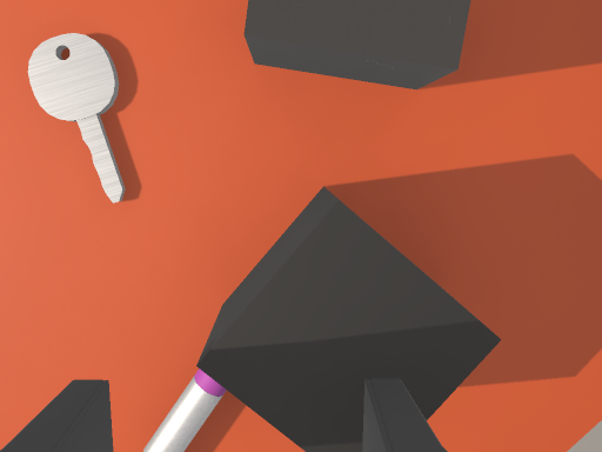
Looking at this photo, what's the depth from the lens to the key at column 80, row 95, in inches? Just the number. 5.9
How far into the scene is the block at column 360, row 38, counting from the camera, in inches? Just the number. 4.6
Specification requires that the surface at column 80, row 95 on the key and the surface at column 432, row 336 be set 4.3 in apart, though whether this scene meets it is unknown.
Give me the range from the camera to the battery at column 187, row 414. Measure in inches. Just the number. 6.1
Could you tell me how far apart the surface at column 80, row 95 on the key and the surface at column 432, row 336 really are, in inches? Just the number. 4.5
